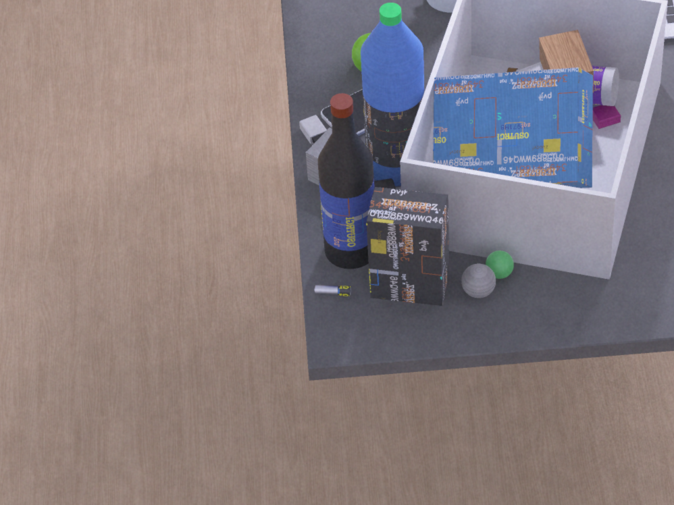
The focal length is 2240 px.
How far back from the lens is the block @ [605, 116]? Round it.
11 feet
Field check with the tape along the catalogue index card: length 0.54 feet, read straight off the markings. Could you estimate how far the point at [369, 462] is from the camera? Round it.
13 feet
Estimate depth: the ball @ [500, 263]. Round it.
10 feet
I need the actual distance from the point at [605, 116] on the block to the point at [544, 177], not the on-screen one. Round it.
1 foot
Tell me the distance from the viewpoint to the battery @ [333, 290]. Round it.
10 feet
